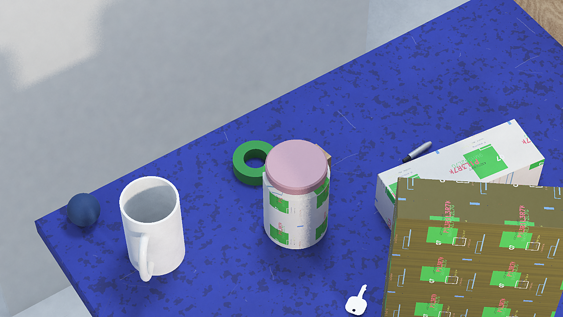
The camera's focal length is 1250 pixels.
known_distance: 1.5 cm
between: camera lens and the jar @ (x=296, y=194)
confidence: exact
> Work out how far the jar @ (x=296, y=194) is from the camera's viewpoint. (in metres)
I think there's been a mix-up: it looks like 1.5 meters, not 1.5 cm.
